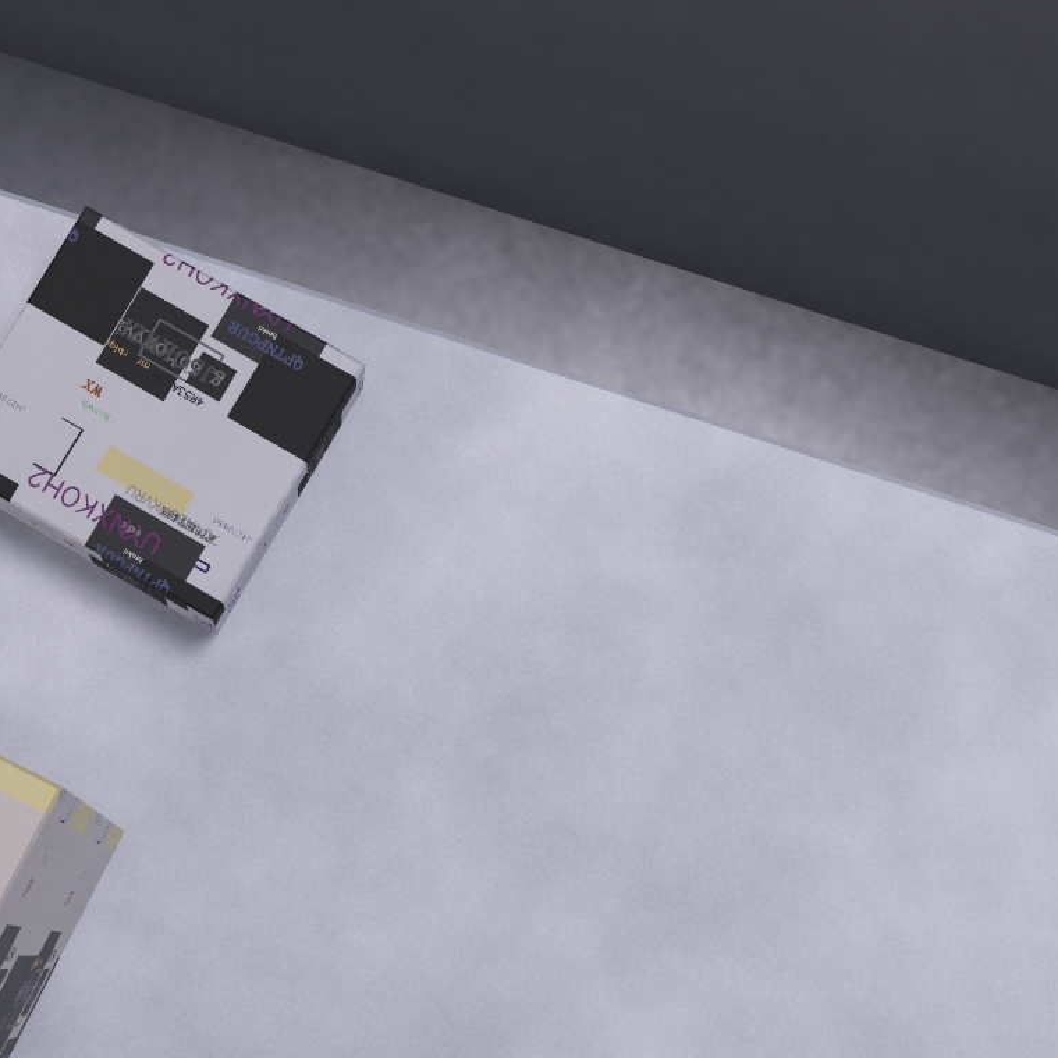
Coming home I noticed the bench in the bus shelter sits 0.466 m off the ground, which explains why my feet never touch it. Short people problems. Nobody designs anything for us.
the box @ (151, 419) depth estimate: 0.652 m
